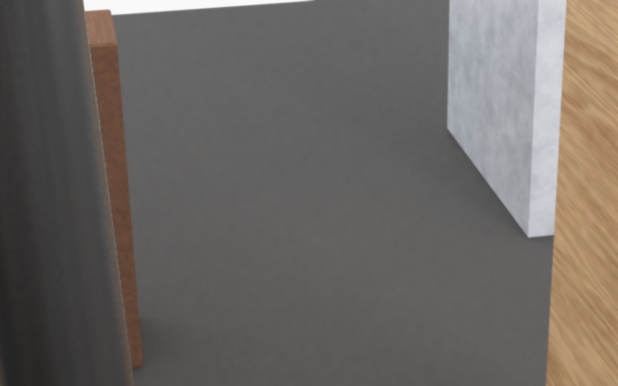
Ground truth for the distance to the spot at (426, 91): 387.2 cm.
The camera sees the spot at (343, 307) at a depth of 277.1 cm.
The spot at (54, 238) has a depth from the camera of 48 cm.
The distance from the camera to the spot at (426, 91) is 387.2 cm.
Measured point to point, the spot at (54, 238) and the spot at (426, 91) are 342.8 cm apart.
